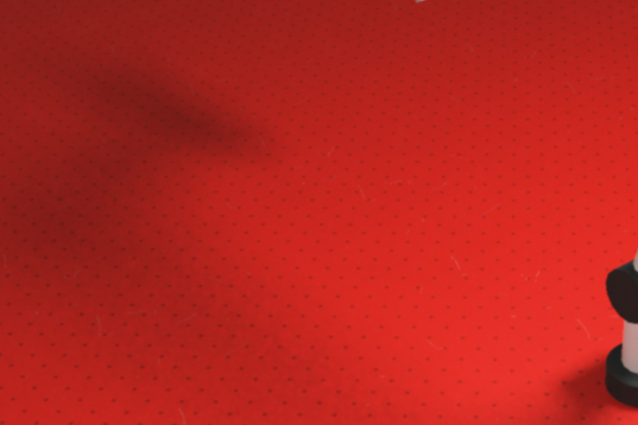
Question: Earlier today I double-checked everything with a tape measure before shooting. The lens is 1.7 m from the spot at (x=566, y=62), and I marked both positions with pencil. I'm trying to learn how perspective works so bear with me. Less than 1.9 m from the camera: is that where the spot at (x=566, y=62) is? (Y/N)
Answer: Y

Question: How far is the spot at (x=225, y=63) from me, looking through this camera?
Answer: Depth: 1.76 m.

